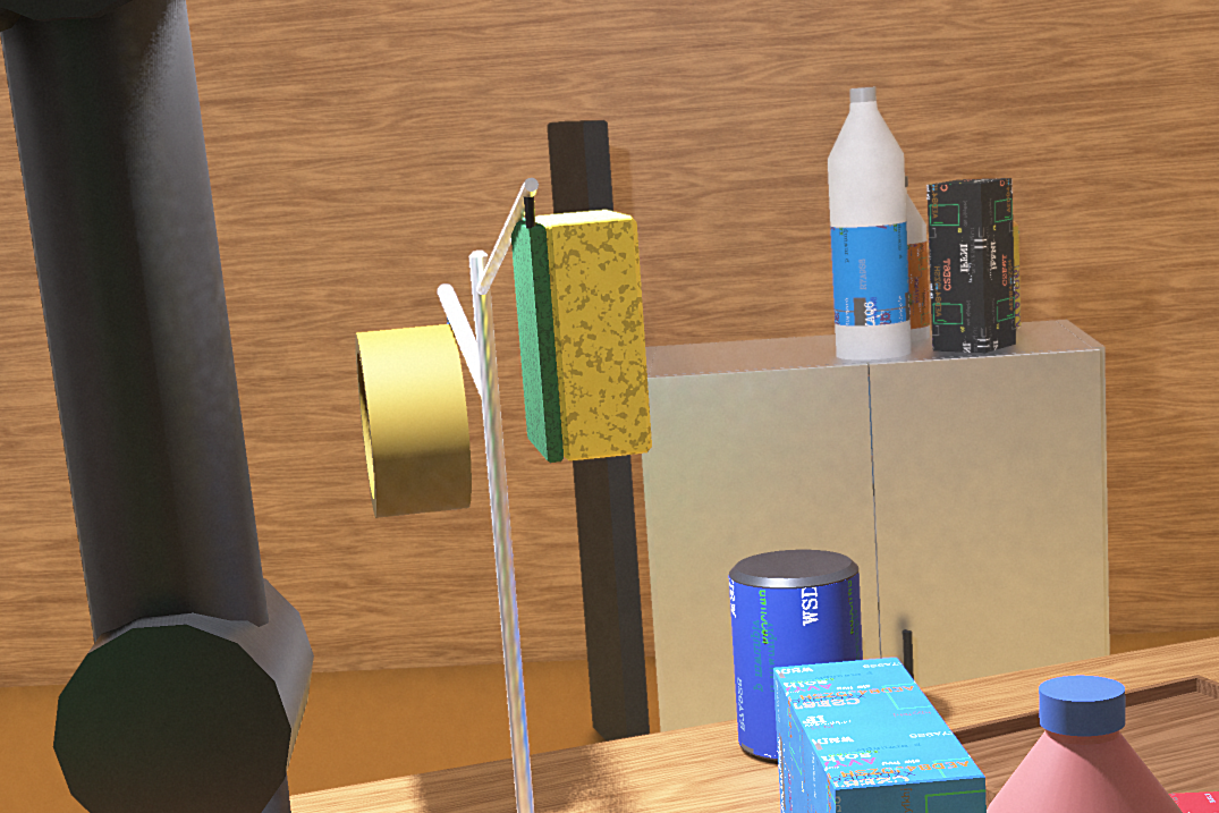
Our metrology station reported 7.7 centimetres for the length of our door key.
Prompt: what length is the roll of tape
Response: 9.2 centimetres

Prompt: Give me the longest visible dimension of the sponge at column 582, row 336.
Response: 8.7 centimetres

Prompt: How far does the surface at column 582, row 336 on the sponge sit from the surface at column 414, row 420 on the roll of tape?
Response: 26.9 centimetres

